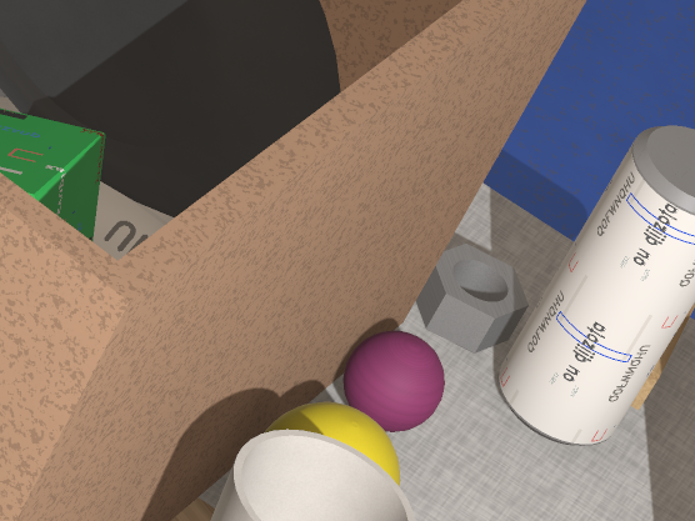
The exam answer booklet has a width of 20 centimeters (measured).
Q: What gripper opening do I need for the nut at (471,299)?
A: 4 centimeters.
